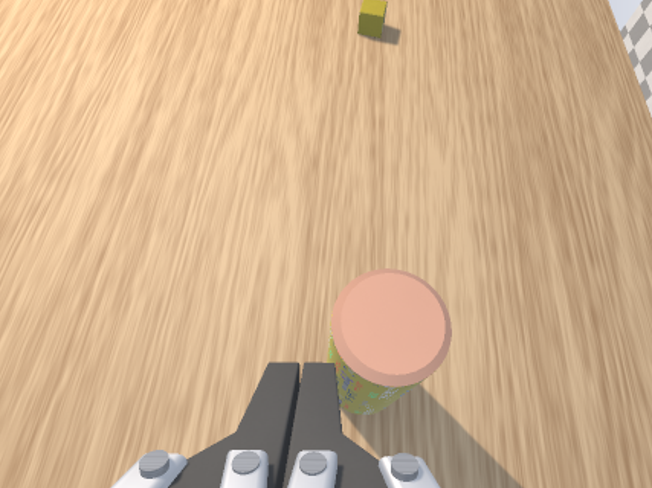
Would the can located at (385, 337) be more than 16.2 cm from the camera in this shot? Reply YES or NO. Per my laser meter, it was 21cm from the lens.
YES
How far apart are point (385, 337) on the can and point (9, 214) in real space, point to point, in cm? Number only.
42.4
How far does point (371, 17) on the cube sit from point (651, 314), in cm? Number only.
48.3
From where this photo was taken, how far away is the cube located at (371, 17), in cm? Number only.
55.2
